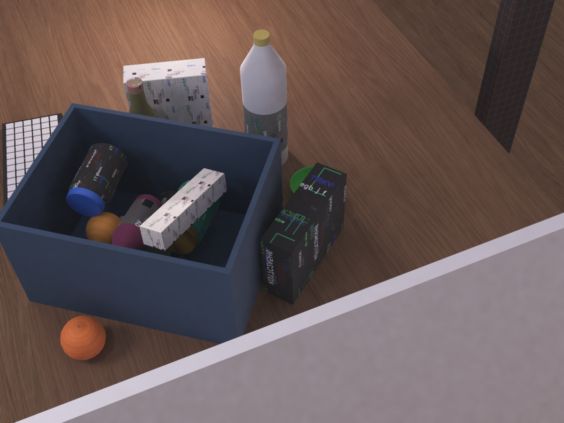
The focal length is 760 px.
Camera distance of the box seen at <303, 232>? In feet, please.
4.2
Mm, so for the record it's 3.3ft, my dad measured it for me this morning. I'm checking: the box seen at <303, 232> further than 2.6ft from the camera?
Yes.
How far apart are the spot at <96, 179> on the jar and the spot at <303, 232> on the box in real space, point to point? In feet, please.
1
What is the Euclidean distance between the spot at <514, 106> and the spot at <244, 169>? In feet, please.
3.7
